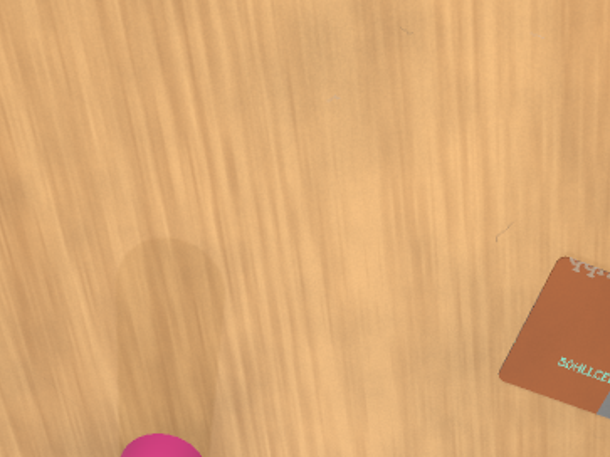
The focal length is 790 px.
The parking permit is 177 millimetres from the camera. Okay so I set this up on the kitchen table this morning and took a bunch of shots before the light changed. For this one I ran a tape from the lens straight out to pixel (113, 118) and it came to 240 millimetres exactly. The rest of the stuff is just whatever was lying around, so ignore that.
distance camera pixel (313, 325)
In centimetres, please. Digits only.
25.8
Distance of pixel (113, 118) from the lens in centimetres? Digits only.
24
